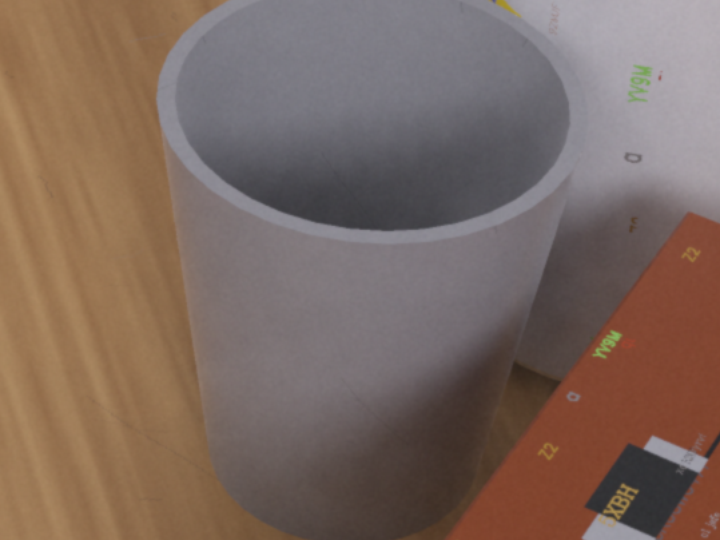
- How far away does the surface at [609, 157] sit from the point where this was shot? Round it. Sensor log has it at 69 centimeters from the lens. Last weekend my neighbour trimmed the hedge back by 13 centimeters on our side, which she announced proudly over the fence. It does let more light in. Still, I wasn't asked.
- 69 centimeters
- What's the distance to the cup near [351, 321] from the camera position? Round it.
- 64 centimeters
